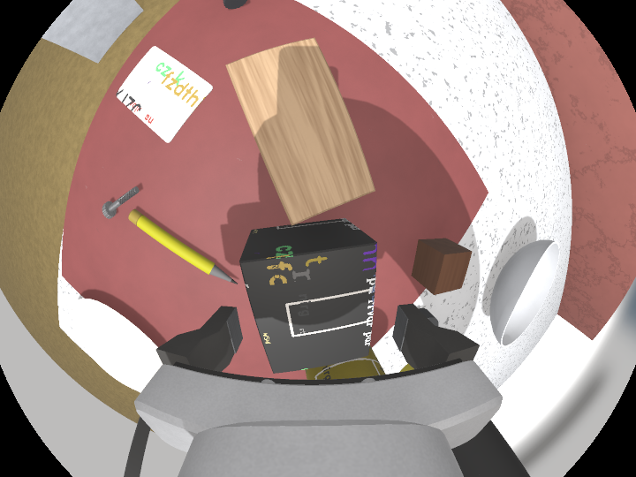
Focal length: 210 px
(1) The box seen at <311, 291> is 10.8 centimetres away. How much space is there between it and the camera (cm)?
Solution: 10.8 centimetres
